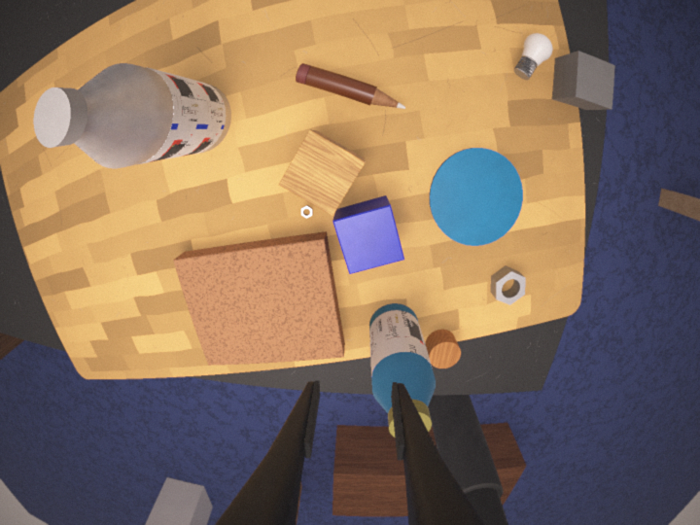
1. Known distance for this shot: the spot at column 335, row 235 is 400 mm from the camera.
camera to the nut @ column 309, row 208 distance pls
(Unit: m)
0.383 meters
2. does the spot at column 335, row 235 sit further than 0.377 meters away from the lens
yes
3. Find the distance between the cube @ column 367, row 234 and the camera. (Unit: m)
0.34 meters
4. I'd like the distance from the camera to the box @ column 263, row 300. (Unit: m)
0.394 meters
